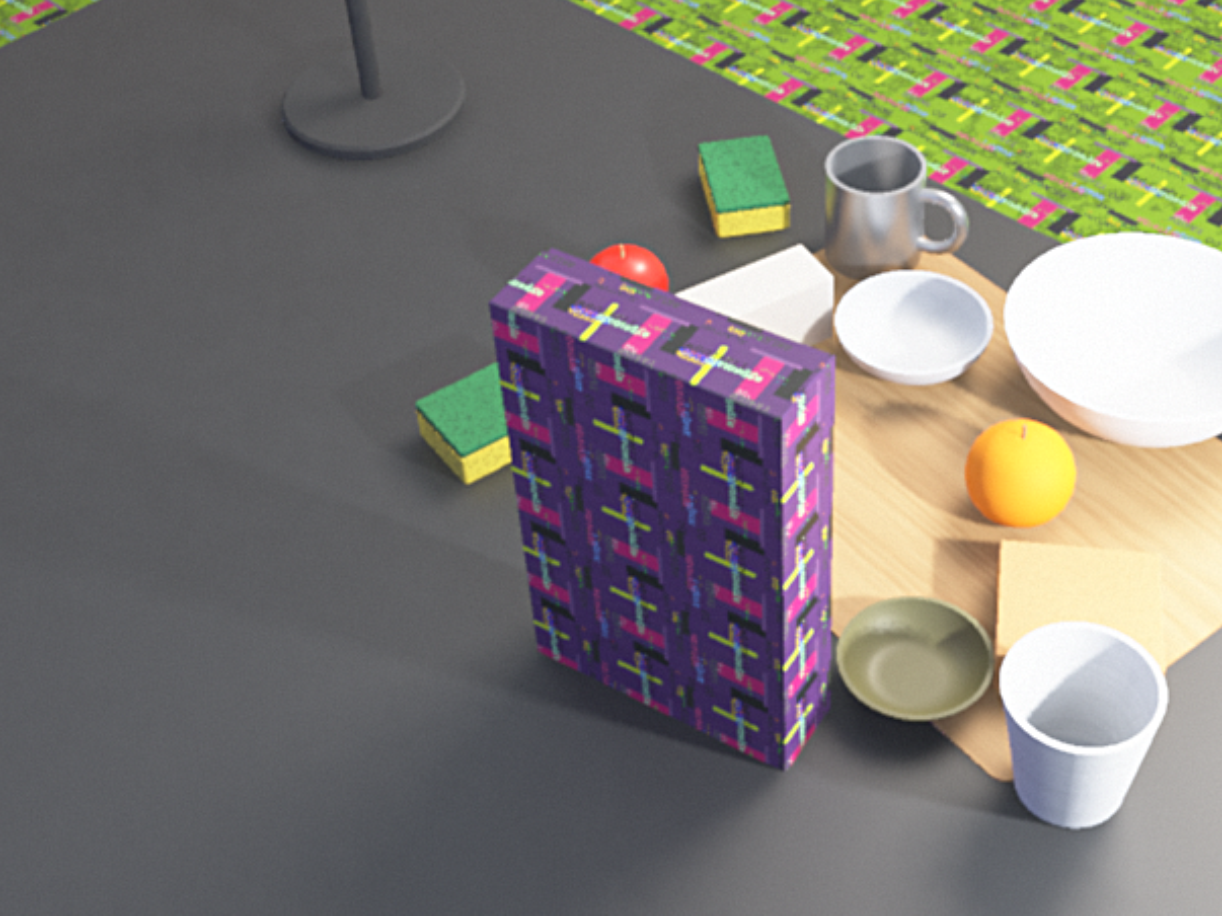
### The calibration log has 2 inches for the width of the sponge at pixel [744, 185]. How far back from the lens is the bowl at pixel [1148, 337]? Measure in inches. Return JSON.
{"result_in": 46.8}

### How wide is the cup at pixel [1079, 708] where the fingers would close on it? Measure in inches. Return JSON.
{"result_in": 3}

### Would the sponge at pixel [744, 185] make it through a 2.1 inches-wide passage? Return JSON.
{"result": true}

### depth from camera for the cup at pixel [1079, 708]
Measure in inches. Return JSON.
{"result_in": 37.7}

